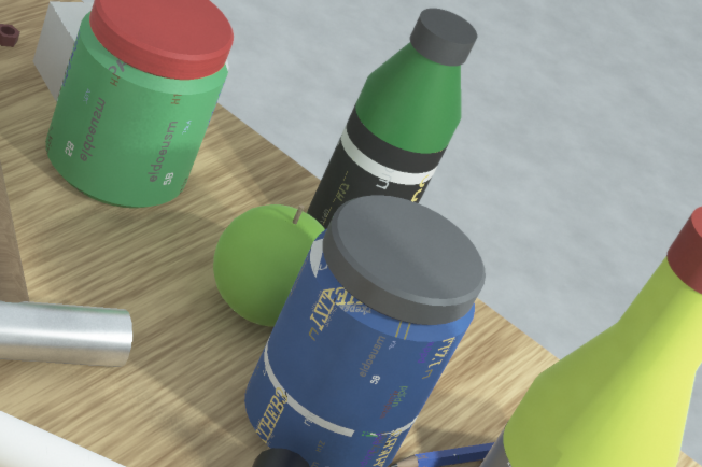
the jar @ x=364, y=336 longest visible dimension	0.12 metres
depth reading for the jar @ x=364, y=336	0.67 metres
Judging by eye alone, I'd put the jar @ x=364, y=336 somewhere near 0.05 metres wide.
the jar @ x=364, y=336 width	0.07 metres
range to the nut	0.91 metres
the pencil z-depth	0.75 metres
